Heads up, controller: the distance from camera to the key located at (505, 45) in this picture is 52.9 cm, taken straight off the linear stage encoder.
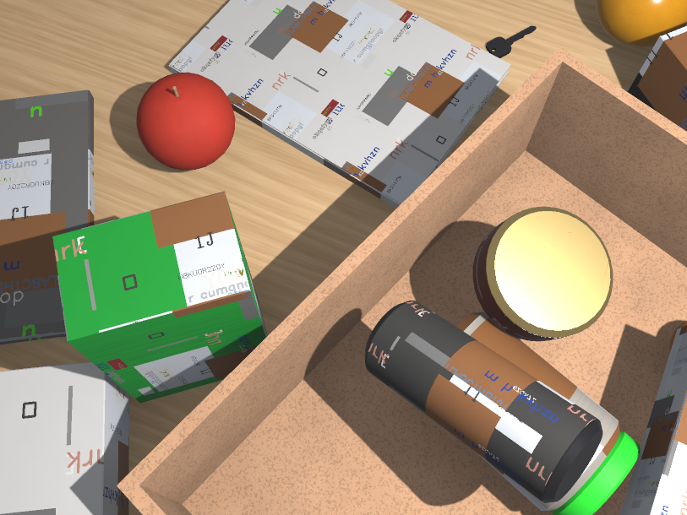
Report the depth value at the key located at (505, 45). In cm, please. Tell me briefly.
52.9 cm.
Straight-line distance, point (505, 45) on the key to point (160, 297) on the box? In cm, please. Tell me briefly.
Straight line: 32.7 cm.
